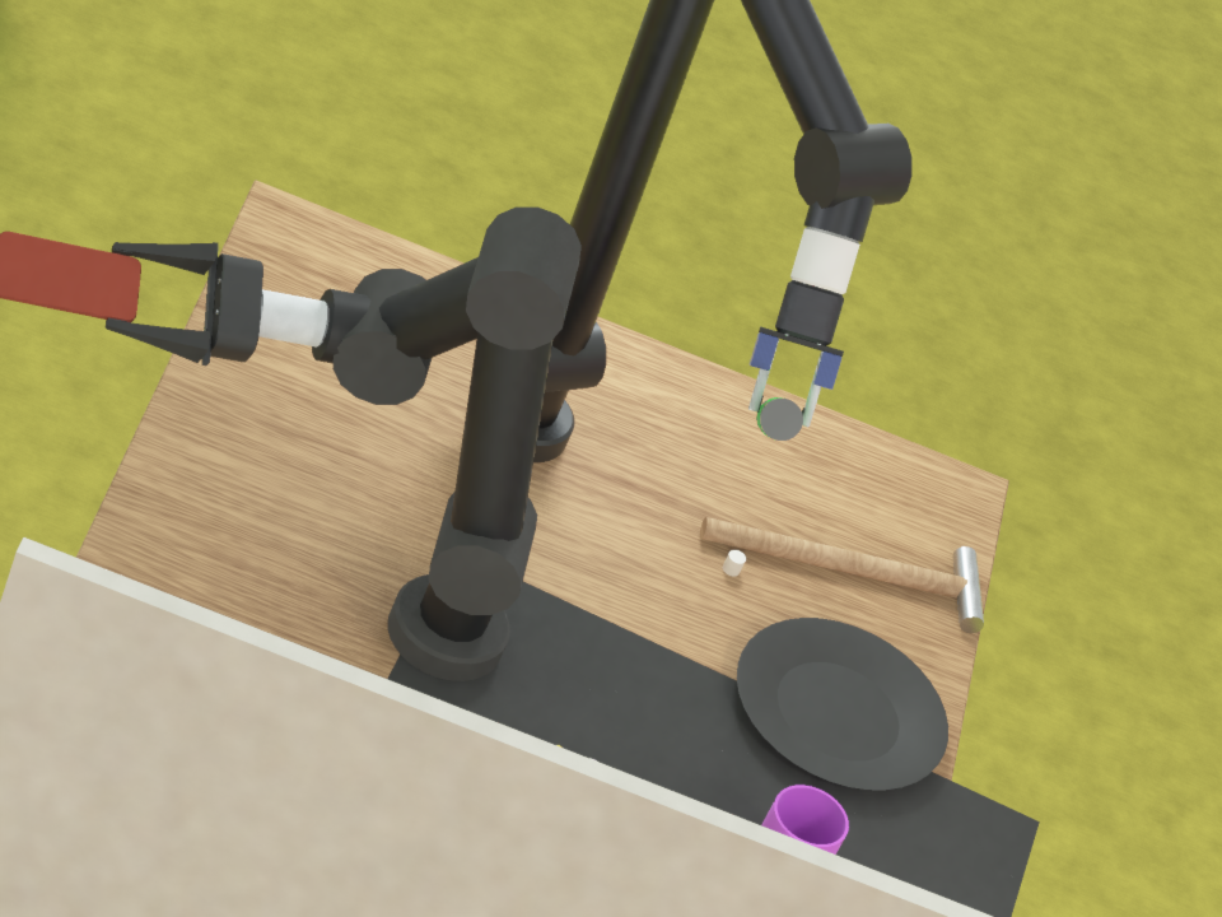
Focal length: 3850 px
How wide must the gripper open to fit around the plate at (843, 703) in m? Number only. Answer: 0.24
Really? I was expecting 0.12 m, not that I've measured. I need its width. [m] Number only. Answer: 0.24
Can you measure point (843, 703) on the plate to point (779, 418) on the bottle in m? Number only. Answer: 0.46
